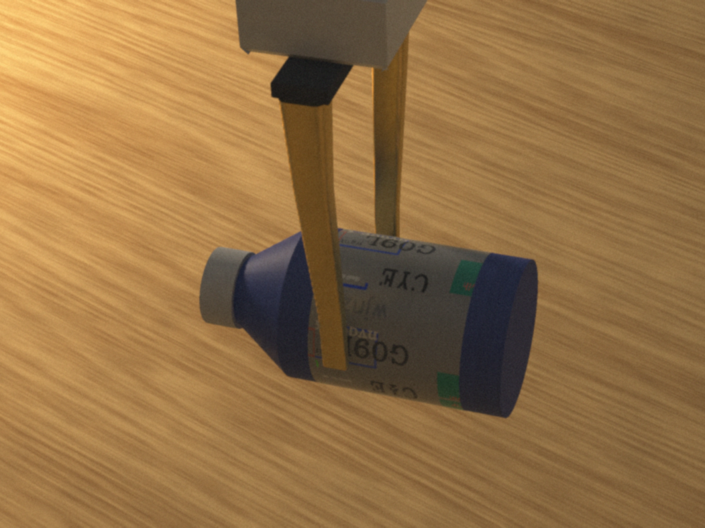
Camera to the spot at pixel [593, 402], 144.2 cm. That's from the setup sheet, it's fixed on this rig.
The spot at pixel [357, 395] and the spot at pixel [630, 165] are 49.8 cm apart.
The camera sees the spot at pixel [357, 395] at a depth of 143.8 cm.
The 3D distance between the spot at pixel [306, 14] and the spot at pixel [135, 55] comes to 128.8 cm.
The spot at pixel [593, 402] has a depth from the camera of 144.2 cm.
